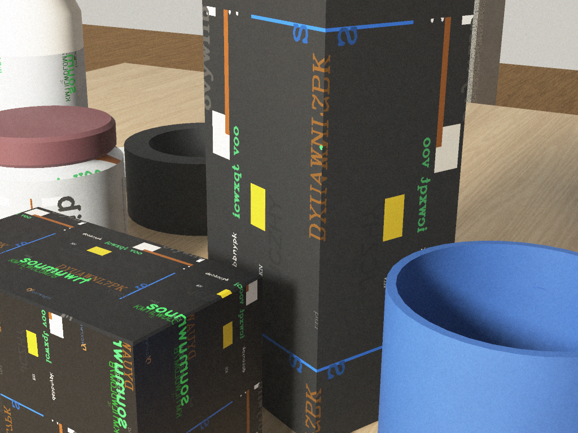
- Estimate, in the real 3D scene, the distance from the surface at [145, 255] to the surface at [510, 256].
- 0.132 m
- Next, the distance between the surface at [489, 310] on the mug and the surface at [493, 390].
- 0.077 m
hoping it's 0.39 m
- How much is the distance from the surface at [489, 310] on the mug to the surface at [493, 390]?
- 0.077 m
